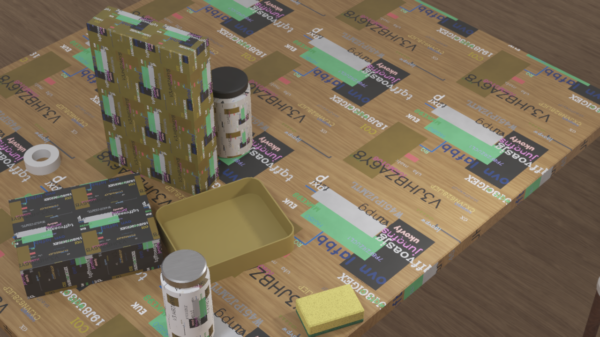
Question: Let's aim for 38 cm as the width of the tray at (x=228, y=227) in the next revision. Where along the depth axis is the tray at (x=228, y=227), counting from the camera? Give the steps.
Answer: Physical span ≈ 19.2 cm
Edge pixels: (168, 251), (281, 209)
Span in pixels = √((281 - 168)² + (251 - 209)²) = 121 px
Focal length ≈ 990 px
Depth = focal length · physical span / span in pixels = 990 · 19.2 / 121 = 157.1 cm
